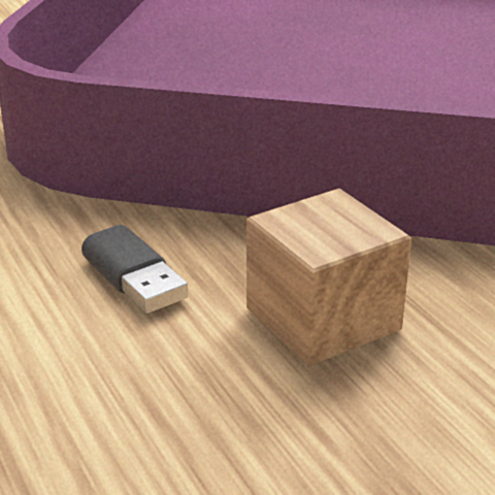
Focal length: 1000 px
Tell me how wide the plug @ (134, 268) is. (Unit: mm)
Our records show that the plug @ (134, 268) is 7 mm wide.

7

